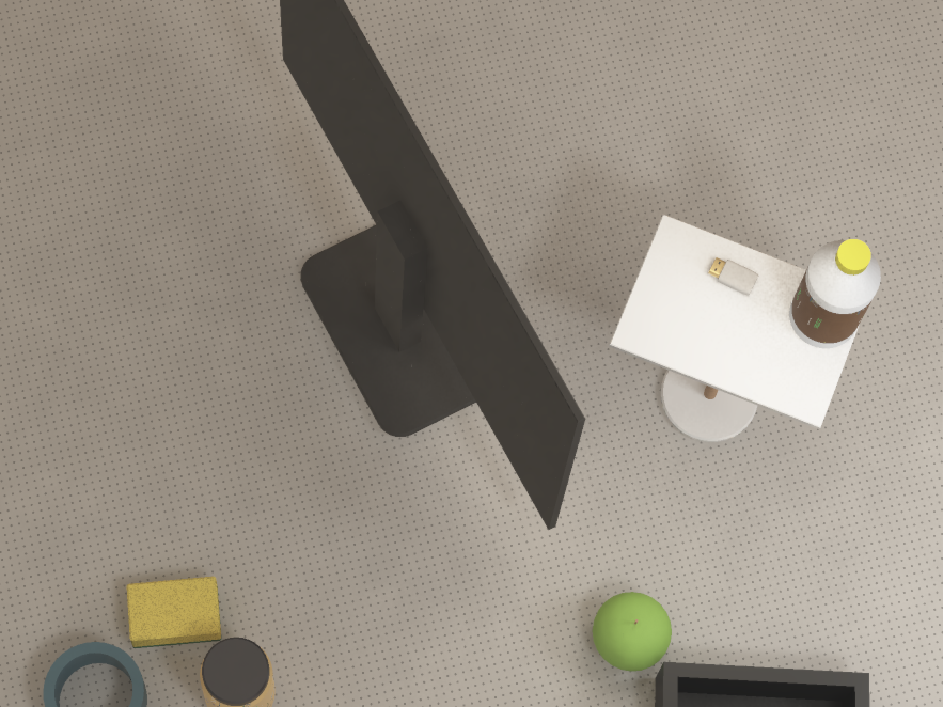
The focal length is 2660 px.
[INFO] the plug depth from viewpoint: 2.54 meters
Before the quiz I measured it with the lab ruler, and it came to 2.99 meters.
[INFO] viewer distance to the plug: 2.99 meters
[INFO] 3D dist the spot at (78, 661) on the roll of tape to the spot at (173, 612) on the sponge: 0.12 meters
